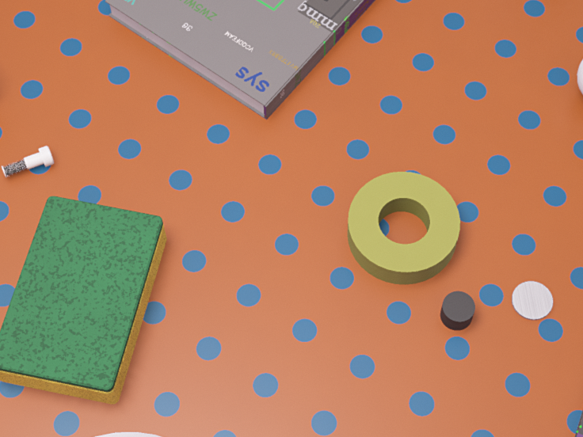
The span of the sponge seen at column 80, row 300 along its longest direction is 115 millimeters.
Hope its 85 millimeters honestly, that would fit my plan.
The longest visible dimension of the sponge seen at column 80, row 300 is 115 millimeters.
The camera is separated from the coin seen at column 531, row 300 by 747 millimeters.
